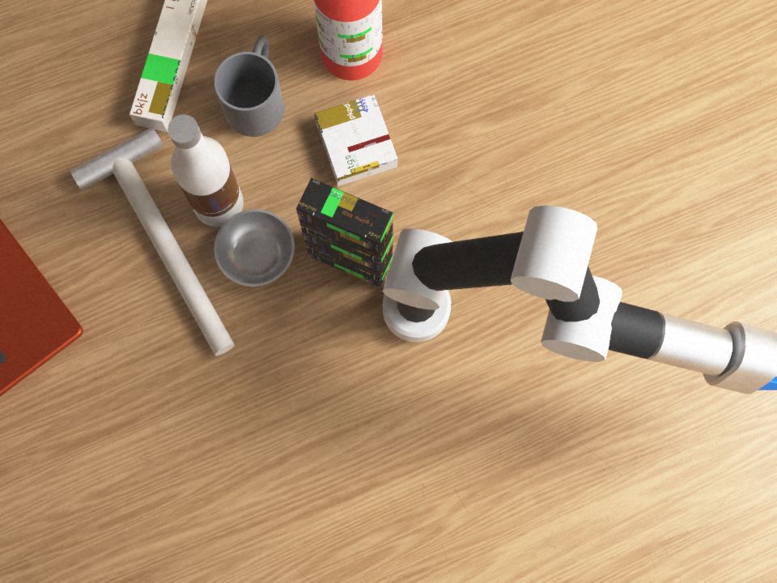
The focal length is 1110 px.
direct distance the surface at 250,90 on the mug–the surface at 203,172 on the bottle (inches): 8.9
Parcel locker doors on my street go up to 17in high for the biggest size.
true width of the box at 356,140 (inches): 3
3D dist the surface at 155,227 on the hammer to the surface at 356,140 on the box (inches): 10.1
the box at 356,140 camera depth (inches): 51.6
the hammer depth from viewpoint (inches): 50.8
